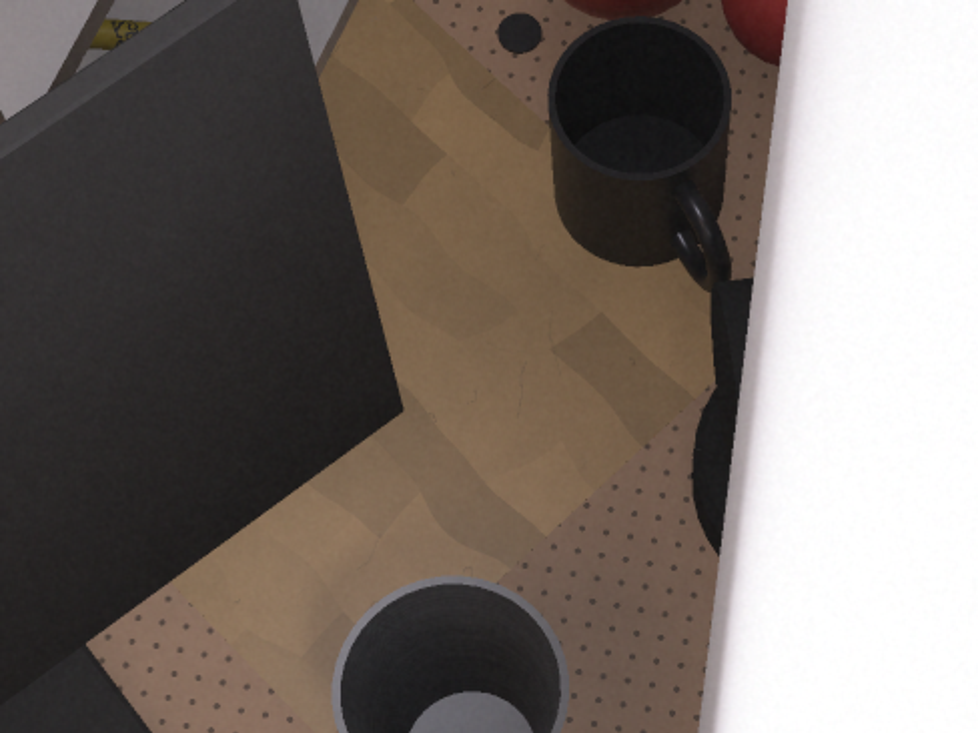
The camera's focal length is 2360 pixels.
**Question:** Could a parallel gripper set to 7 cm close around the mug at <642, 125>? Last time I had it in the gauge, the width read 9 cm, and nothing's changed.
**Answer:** nope

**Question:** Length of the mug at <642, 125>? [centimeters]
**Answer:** The overall length of the mug at <642, 125> works out to 14 cm.

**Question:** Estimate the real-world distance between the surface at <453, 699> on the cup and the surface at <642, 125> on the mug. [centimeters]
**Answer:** In the real scene, the surface at <453, 699> on the cup and the surface at <642, 125> on the mug are separated by 34 cm, point to point.

